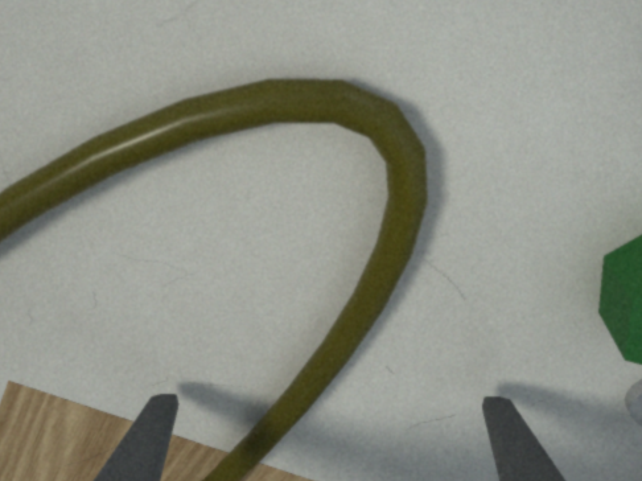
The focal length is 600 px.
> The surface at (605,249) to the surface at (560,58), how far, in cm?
4 centimetres
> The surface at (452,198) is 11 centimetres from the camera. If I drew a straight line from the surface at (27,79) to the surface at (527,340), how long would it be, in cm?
11 centimetres
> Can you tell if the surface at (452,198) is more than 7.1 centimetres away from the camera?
Yes
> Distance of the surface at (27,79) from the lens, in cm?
9.7 centimetres
